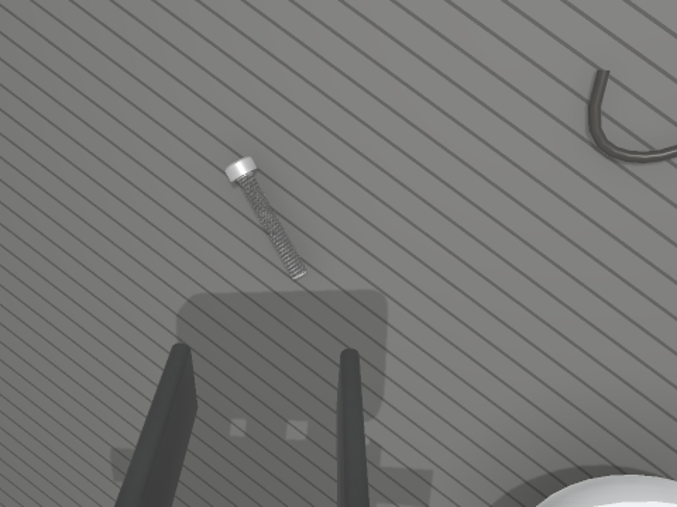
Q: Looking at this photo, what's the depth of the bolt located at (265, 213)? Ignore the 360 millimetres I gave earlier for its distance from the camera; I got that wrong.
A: I'd estimate 224 millimetres.
